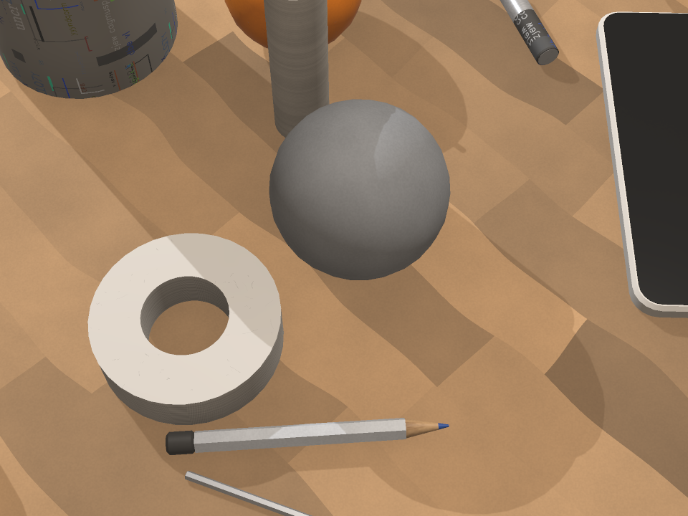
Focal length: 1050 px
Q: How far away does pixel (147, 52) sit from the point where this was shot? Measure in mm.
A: 440 mm
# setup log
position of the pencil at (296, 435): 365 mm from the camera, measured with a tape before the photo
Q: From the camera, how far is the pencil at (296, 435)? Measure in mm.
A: 365 mm
